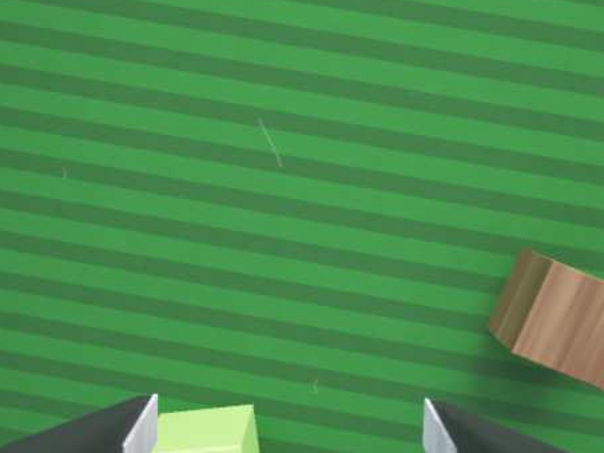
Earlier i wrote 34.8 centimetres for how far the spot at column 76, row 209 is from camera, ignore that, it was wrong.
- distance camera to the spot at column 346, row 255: 29.5 centimetres
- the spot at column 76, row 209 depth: 29.7 centimetres
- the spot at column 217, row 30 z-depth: 28.6 centimetres
